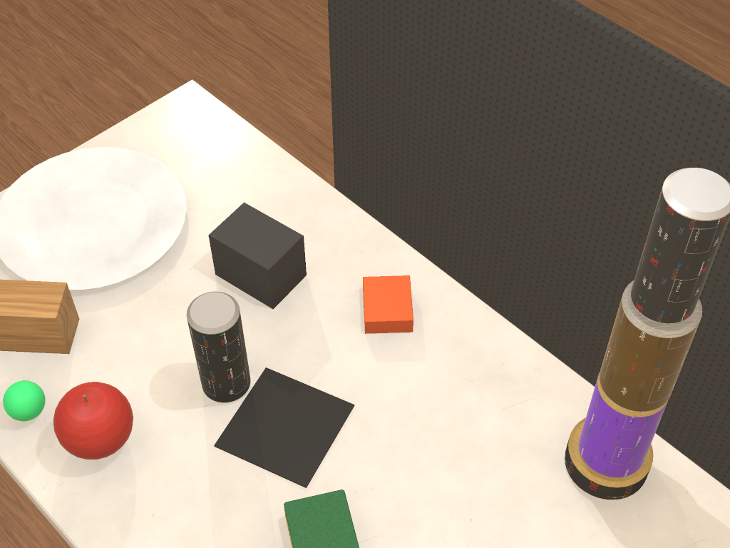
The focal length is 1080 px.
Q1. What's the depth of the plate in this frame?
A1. 52.2 in.

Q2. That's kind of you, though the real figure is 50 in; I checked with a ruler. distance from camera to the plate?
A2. 50 in.

